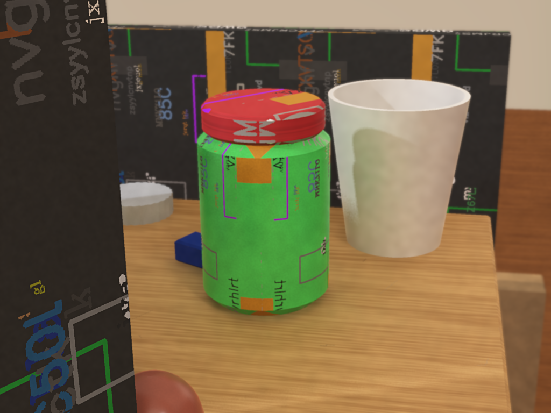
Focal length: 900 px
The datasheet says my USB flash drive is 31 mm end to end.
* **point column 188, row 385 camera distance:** 348 mm
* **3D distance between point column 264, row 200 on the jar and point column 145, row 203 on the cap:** 176 mm
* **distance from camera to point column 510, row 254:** 2855 mm
